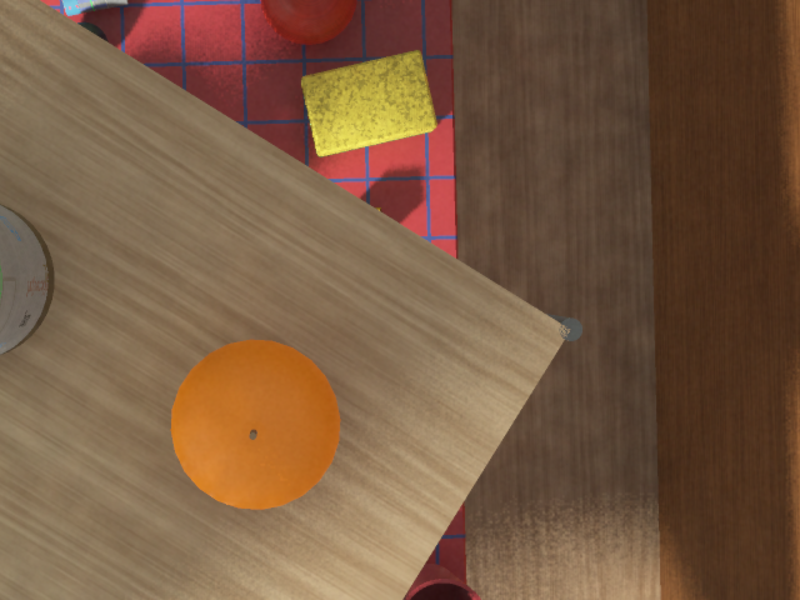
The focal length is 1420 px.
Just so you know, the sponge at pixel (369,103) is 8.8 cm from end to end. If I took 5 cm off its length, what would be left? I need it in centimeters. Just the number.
3.8
